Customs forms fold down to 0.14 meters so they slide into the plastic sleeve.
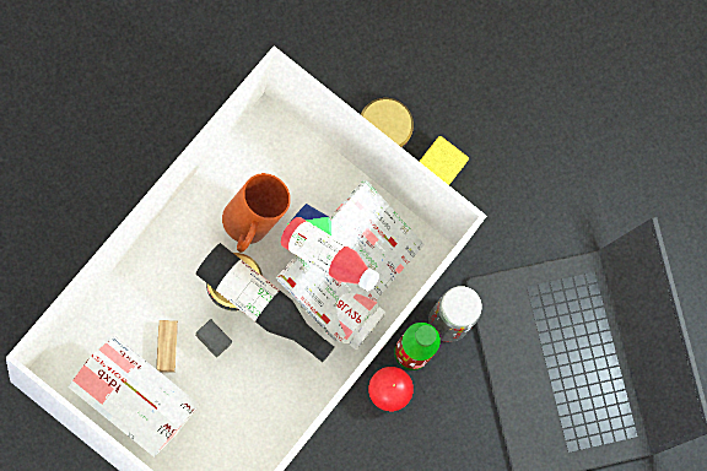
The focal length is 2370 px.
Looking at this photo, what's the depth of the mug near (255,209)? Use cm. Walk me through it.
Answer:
True size ≈ 7.1 cm
Opposite edges: (236, 194), (272, 226)
Size in pixels = sqrt((272 - 236)^2 + (226 - 194)^2) = 48 px
Distance = focal length * true size / size in pixels = 2370 * 7.1 / 48 = 350.6 cm
